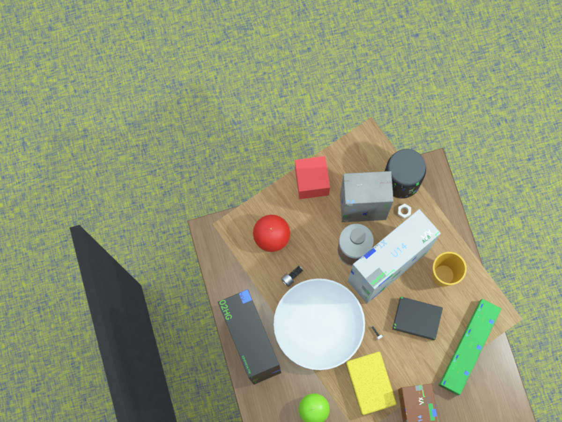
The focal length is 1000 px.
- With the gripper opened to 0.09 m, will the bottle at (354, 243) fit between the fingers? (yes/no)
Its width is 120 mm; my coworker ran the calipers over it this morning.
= No
